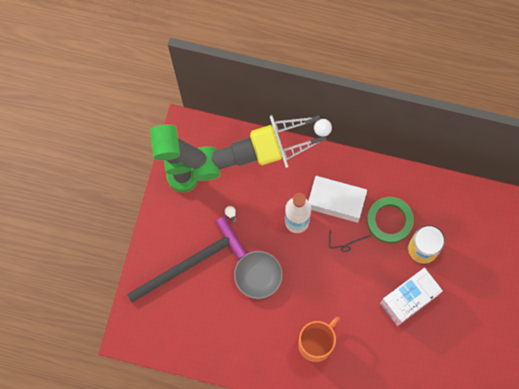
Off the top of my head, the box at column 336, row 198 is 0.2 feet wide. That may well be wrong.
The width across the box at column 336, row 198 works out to 0.3 feet.
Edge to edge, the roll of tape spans 0.4 feet.
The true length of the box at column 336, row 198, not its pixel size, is 0.4 feet.
